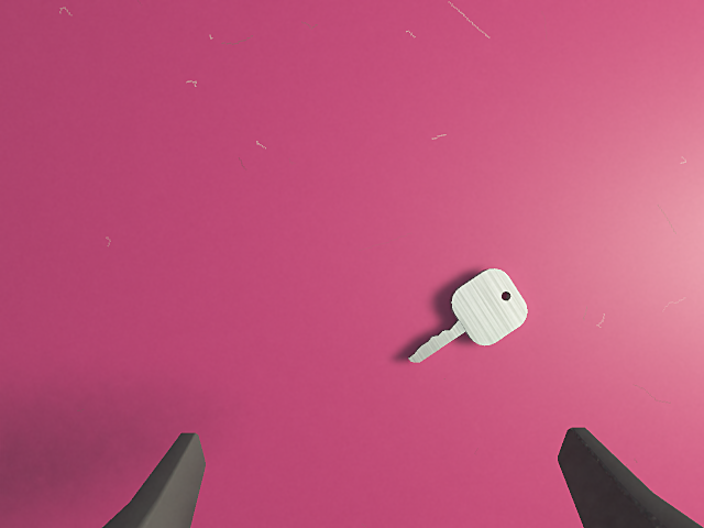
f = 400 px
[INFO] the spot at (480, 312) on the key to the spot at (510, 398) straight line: 0.04 m
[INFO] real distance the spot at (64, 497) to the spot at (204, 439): 0.061 m
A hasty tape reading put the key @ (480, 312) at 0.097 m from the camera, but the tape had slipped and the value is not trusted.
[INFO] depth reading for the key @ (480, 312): 0.169 m
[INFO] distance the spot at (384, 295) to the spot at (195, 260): 0.08 m
